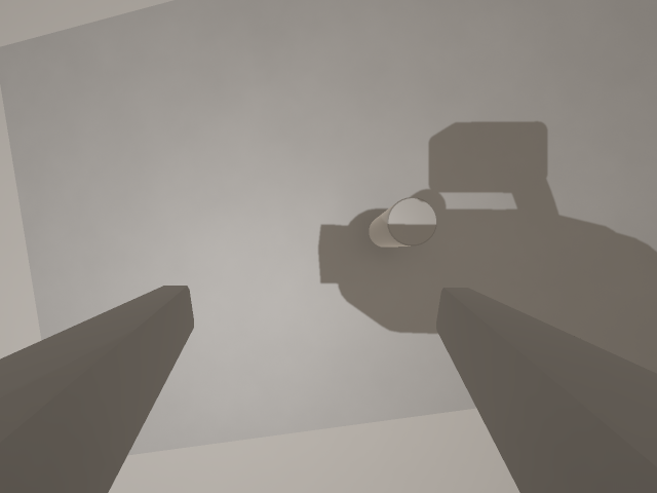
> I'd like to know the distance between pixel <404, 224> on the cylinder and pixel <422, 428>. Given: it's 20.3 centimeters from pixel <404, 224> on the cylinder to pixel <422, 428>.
20.3 centimeters
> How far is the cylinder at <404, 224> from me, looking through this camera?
17.8 centimeters
